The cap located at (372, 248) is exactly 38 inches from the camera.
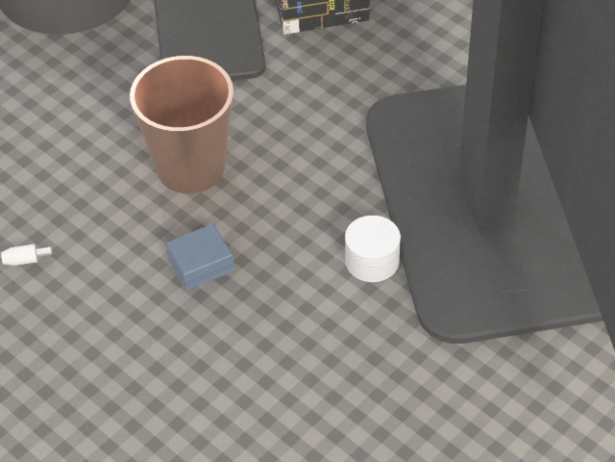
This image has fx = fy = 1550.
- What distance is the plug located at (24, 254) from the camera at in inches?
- Approximately 38.8 inches.
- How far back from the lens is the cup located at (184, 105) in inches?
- Approximately 40.6 inches.
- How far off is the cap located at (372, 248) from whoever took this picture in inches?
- 38 inches.
